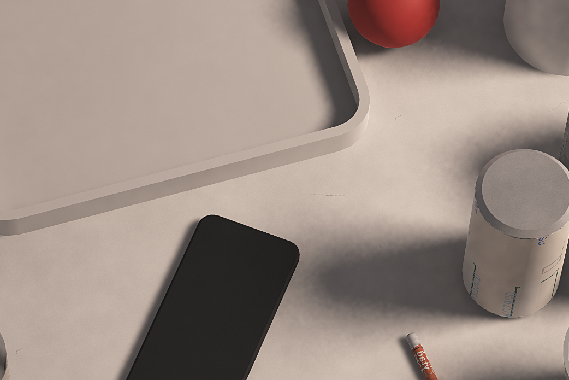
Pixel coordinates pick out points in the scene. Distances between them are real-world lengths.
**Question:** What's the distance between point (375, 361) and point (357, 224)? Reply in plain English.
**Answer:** Going straight from point (375, 361) to point (357, 224) covers 0.1m.

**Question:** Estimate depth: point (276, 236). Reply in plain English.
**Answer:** Relative to the camera, point (276, 236) sits at a depth of 2.06m.

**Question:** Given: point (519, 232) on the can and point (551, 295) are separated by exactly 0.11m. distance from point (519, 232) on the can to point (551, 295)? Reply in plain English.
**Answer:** Between point (519, 232) on the can and point (551, 295), the distance is 0.11m.

